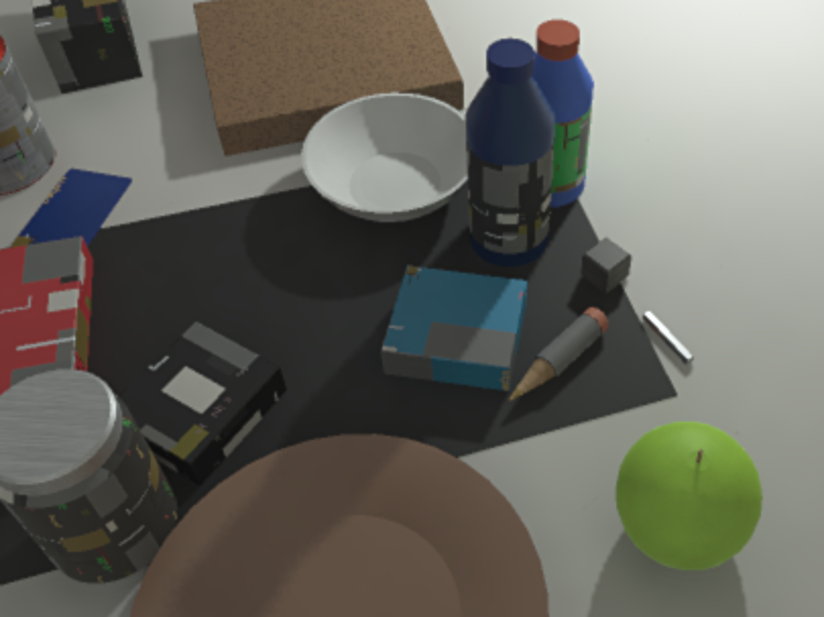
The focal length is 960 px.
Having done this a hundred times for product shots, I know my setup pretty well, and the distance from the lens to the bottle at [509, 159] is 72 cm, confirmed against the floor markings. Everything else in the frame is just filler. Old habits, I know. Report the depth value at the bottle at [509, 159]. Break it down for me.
Depth = 72.0 cm (given)
There's nothing to calculate: the depth is 72.0 cm.
